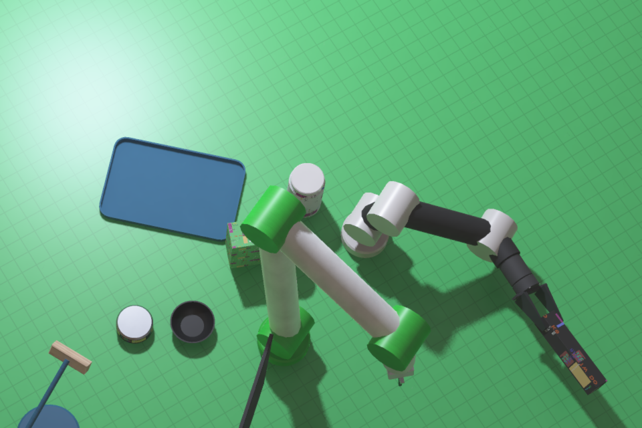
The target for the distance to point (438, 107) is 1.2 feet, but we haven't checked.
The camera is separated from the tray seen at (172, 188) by 15 feet.
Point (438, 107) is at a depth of 15.4 feet.
